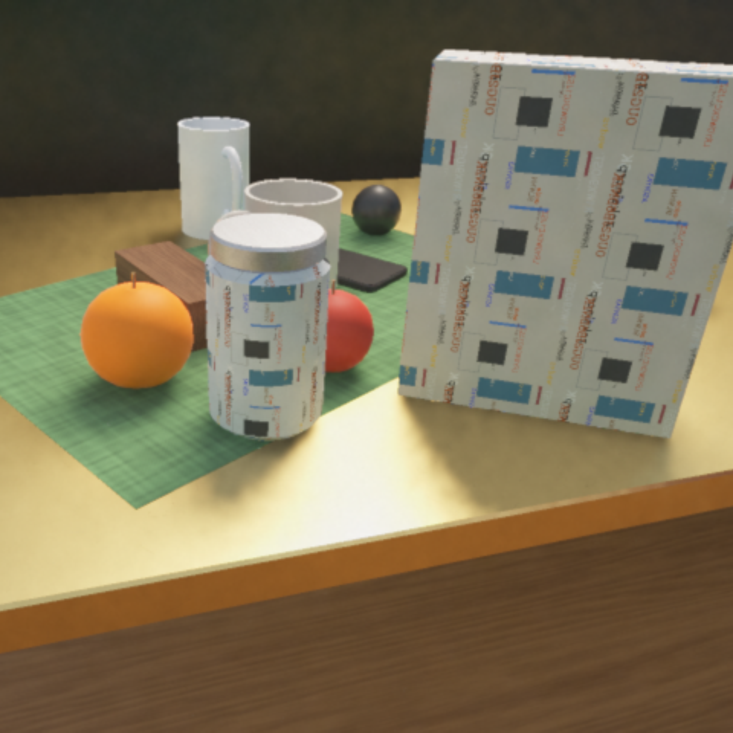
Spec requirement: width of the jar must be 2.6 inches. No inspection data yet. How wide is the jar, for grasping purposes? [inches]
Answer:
2.7 inches.
